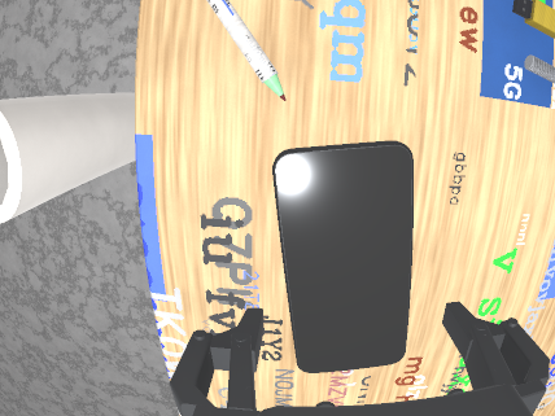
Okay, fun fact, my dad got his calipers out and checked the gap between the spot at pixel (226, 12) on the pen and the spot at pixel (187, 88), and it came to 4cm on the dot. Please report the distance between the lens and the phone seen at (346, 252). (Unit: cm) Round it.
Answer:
16
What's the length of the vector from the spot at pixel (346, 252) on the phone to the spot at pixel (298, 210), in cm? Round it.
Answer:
3
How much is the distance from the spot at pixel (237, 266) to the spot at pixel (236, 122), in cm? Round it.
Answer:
7
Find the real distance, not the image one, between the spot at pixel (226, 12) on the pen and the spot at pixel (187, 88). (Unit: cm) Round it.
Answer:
4
